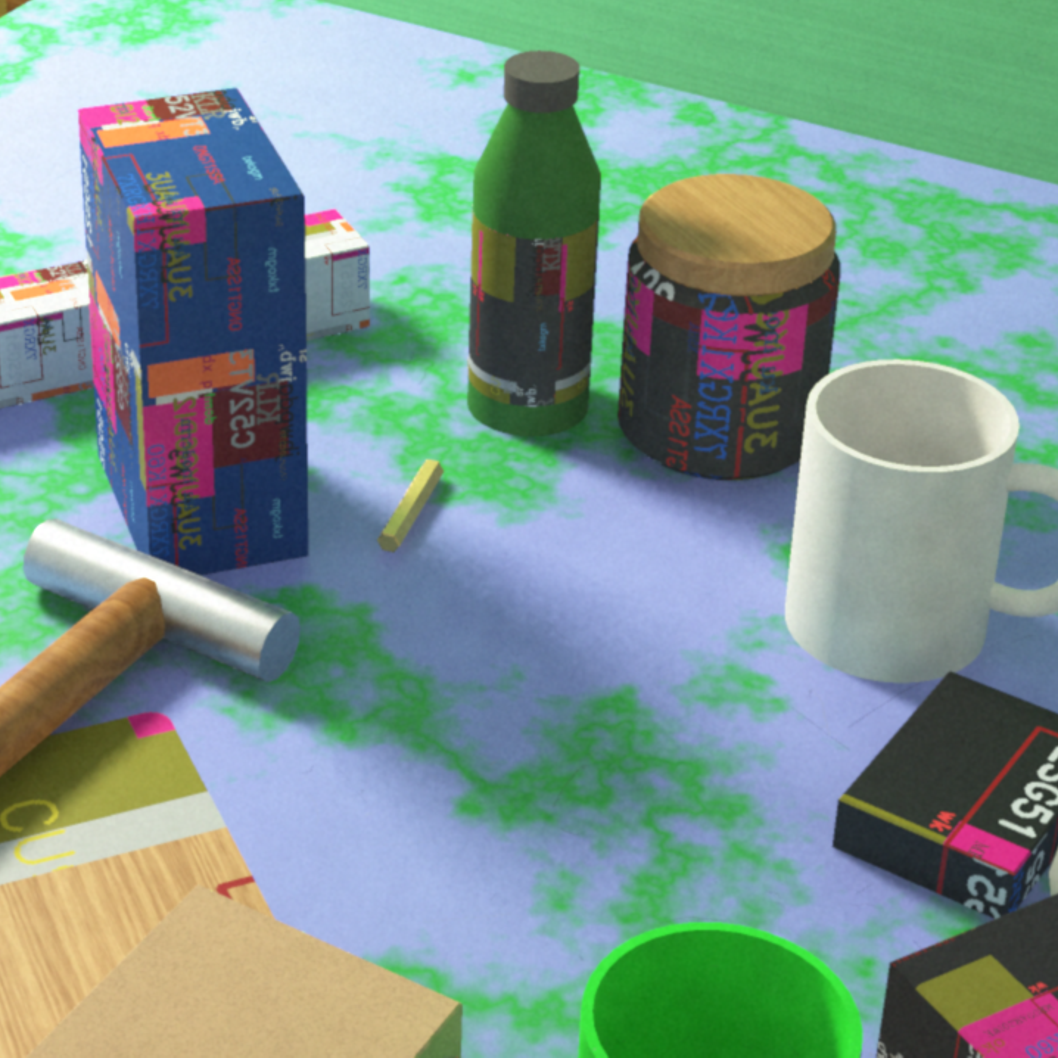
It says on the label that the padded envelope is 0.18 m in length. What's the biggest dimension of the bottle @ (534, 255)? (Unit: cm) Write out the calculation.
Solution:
Distance ≈ 109.5 cm
Edges: (527, 435), (542, 51)
Size in pixels = sqrt((542 - 527)^2 + (435 - 51)^2) = 384 px
Focal length ≈ 2680 px
Physical size = distance * size in pixels / focal length = 109.5 * 384 / 2680 = 15.7 cm
